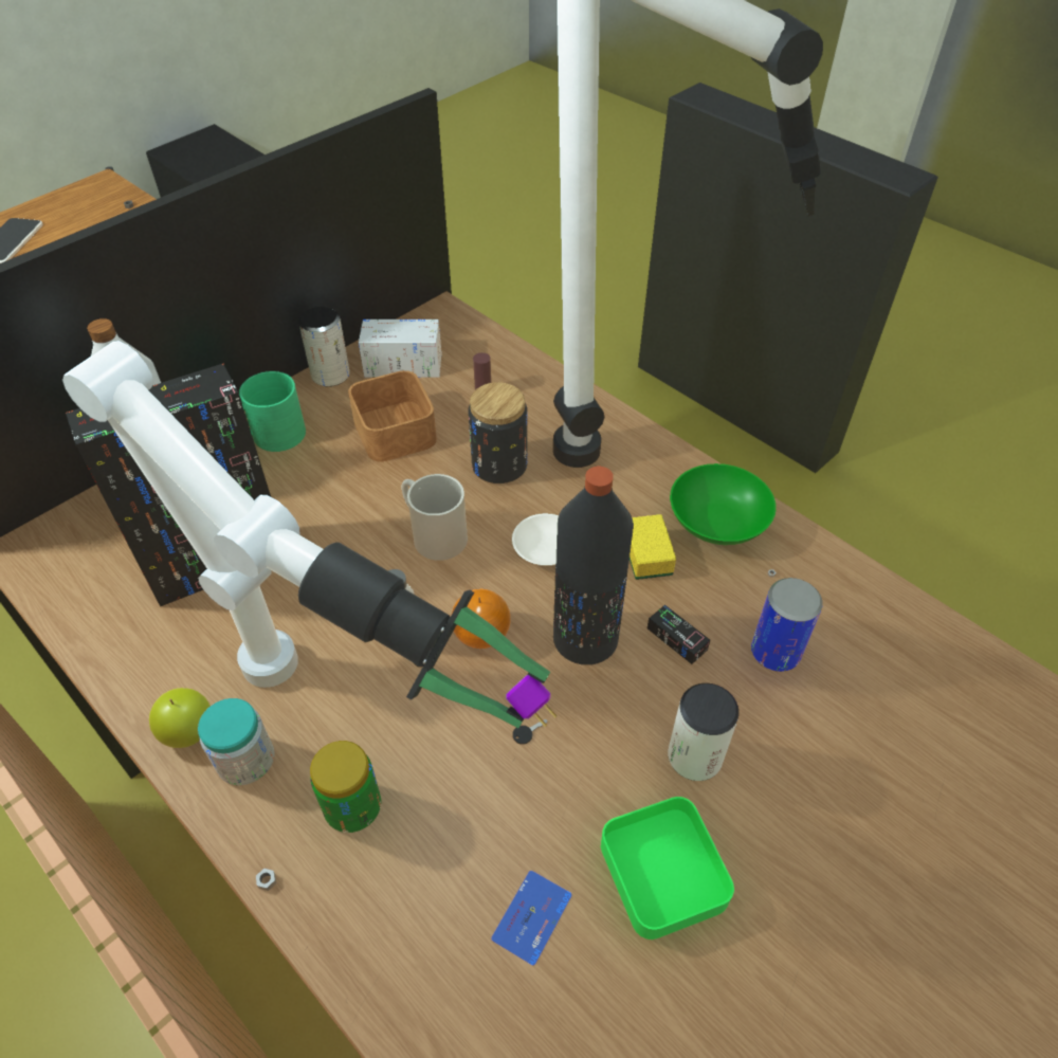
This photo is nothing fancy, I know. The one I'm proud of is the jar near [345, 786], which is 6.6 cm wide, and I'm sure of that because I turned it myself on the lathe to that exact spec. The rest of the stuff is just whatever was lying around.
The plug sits 84 cm from the camera.
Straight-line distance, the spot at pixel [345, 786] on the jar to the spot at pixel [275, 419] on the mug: 65.5 cm.
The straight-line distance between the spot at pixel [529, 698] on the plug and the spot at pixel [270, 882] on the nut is 40.8 cm.
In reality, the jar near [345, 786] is 6.6 cm wide.
